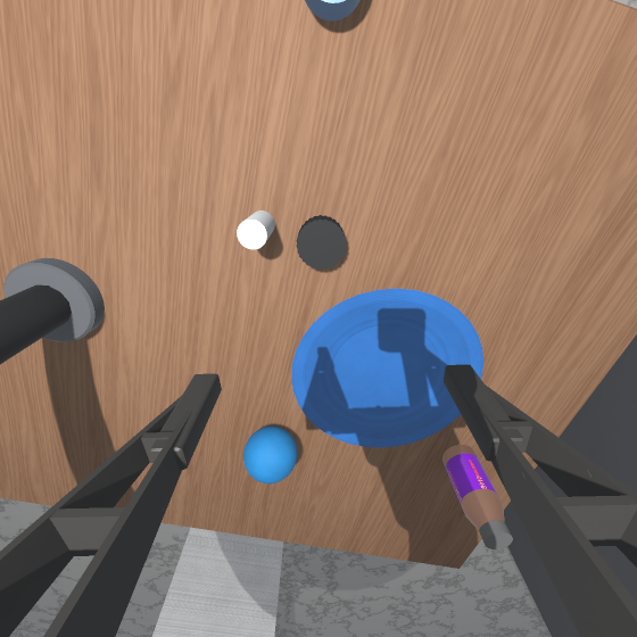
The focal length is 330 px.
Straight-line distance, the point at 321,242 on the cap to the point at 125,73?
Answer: about 212 millimetres
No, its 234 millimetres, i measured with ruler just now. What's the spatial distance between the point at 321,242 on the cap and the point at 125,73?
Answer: 234 millimetres
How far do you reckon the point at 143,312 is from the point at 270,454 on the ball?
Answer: about 237 millimetres
